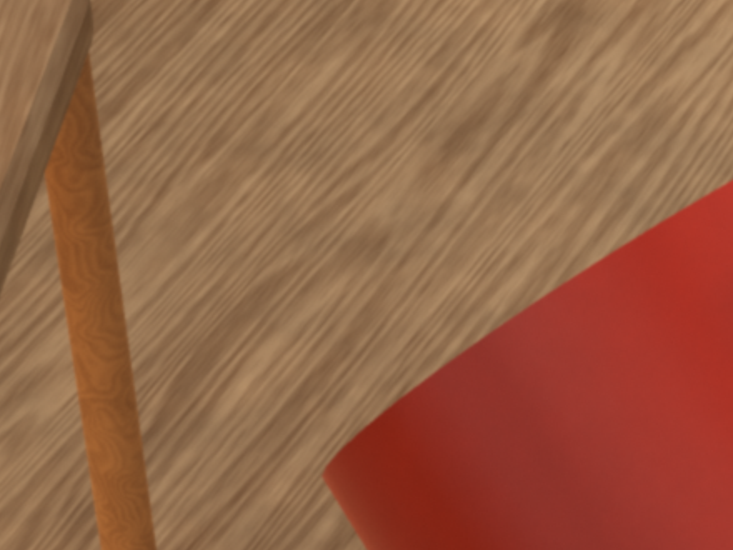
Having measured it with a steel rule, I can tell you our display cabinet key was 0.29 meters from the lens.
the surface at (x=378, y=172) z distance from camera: 2.145 meters
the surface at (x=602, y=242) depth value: 2.077 meters
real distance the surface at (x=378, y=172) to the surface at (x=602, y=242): 0.16 meters
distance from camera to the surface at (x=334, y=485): 0.459 meters
